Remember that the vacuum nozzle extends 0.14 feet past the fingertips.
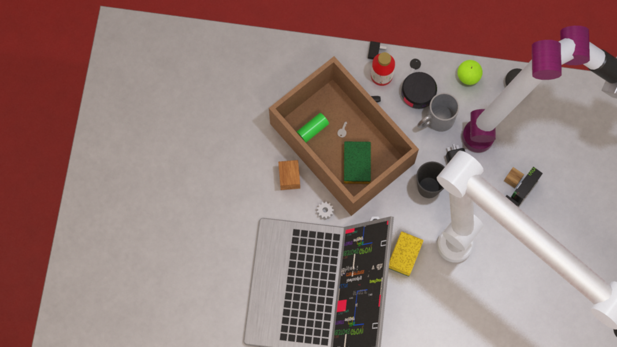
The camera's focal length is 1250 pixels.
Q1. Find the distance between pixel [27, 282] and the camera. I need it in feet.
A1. I'd say 12.2 feet.

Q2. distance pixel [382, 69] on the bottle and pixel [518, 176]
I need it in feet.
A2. That's roughly 1.3 feet.

